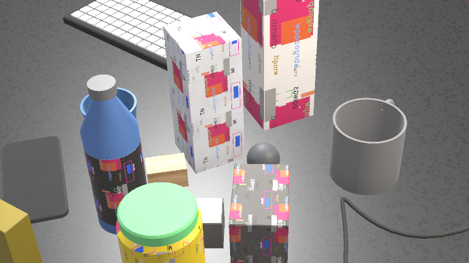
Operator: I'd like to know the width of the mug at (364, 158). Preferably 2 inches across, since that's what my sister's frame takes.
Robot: 3 inches
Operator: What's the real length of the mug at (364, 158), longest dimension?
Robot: 5 inches
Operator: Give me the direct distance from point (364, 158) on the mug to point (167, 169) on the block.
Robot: 10 inches
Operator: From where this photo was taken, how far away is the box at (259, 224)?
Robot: 31 inches
